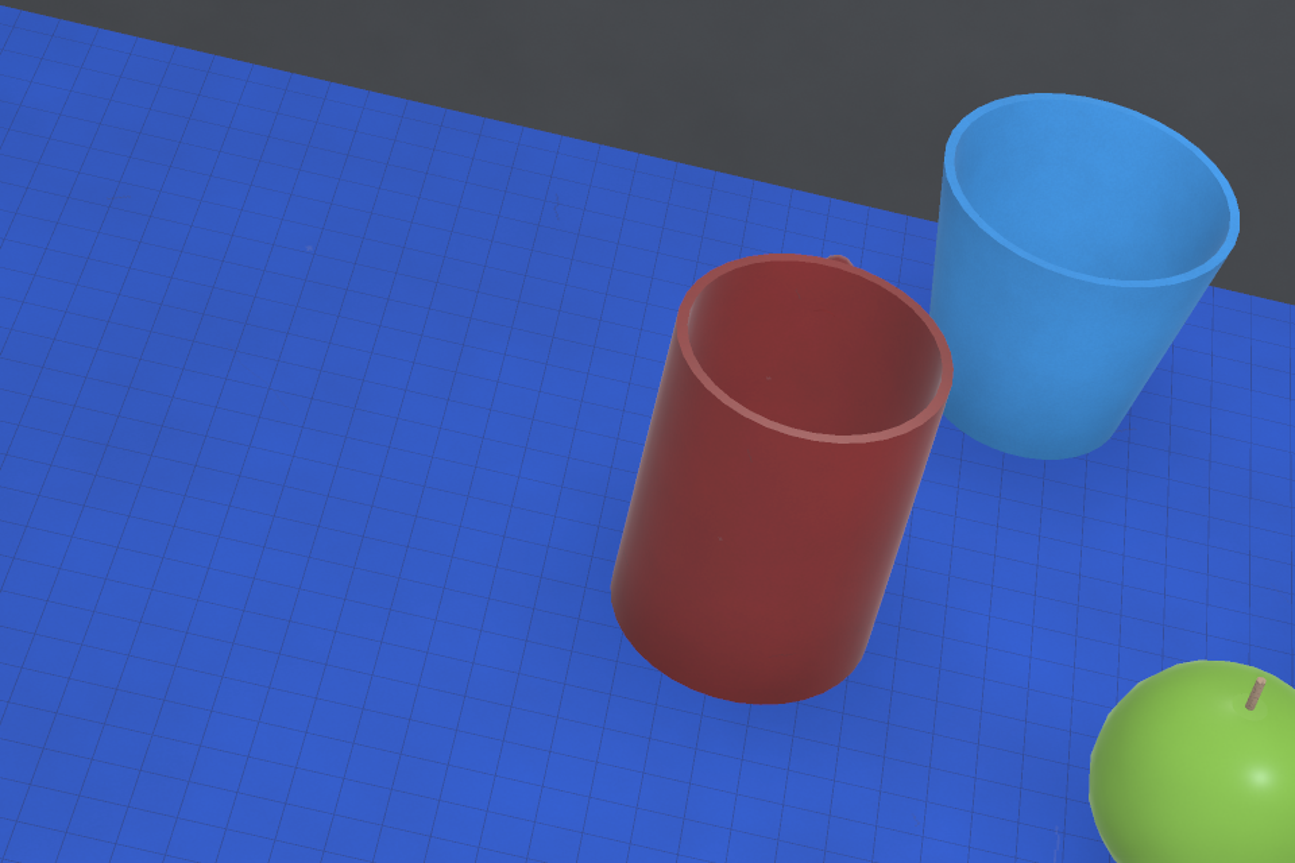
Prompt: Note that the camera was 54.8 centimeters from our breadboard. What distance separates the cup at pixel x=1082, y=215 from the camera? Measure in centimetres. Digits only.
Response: 107.3

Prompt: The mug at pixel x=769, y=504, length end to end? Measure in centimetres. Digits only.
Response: 12.6

